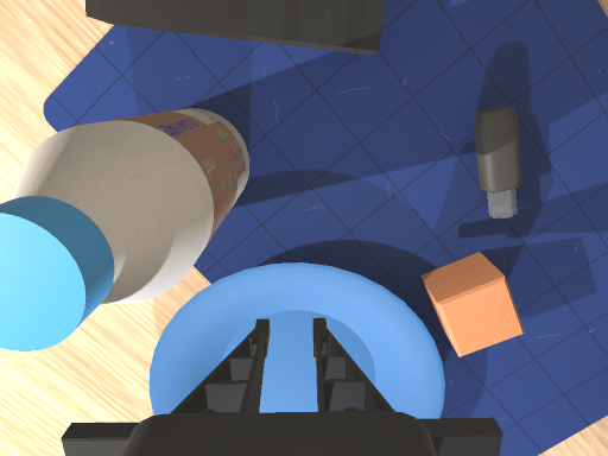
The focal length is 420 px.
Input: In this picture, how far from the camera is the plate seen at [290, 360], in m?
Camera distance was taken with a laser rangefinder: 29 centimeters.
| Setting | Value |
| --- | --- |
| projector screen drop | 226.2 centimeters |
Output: 0.29 m
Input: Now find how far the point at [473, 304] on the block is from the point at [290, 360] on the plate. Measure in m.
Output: 0.126 m
